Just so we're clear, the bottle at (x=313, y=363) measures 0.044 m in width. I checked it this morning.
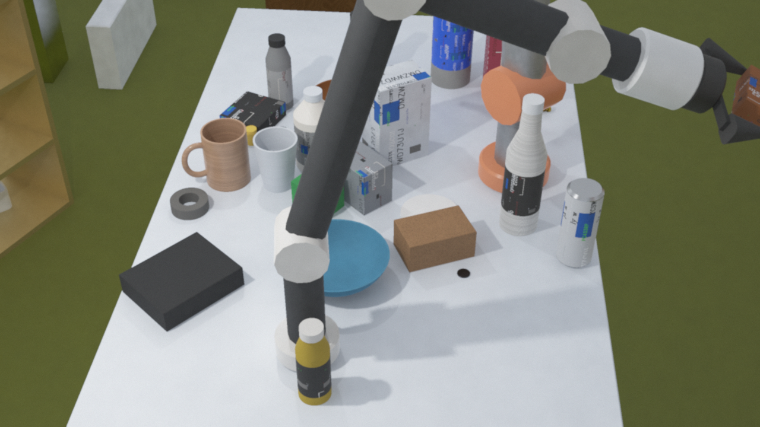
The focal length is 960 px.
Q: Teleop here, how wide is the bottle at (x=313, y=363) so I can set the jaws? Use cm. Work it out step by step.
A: Actual size = 4.4 cm (from the question)
So the width is 4.4 cm.
